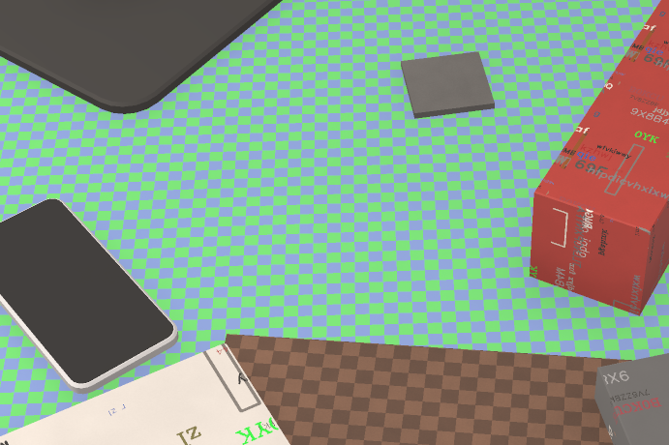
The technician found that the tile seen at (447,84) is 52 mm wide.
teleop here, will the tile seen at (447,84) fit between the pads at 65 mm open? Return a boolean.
True

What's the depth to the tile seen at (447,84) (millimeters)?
~1078 mm

